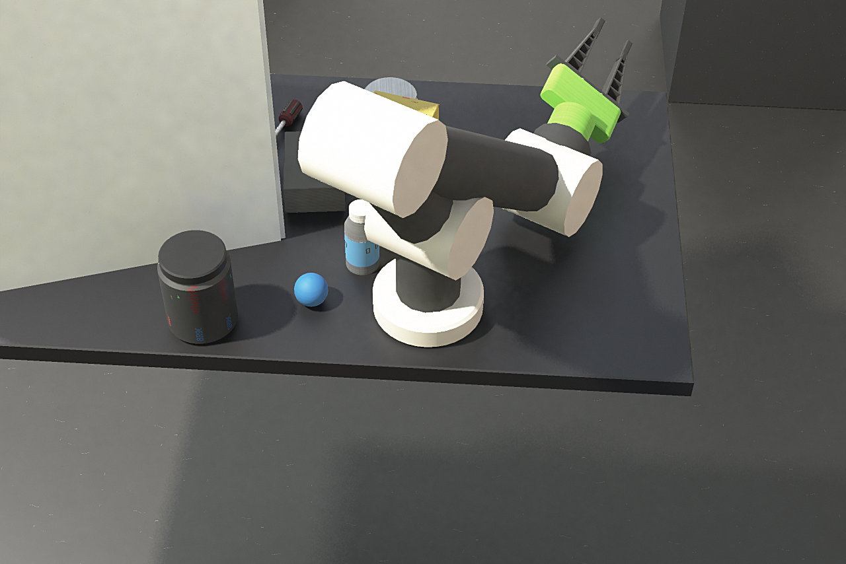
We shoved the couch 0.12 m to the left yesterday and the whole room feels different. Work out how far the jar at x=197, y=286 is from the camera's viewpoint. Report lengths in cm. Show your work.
Actual size ≈ 14.1 cm
Edge pixels: (188, 230), (205, 343)
Size in pixels = sqrt((205 - 188)^2 + (343 - 230)^2) = 114 px
Focal length ≈ 1350 px
Distance = focal length * actual size / size in pixels = 1350 * 14.1 / 114 = 167.0 cm
